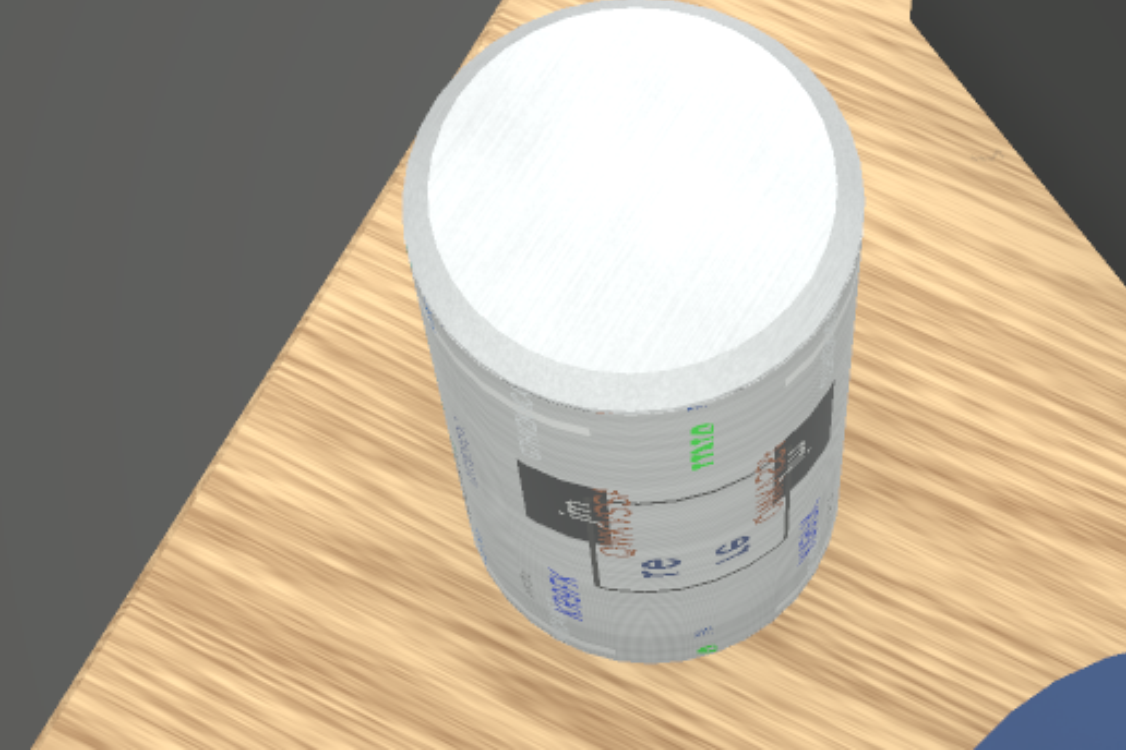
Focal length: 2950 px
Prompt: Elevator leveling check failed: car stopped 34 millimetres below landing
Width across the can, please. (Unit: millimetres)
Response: ~65 mm.

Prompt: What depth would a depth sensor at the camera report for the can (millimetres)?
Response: ~408 mm.

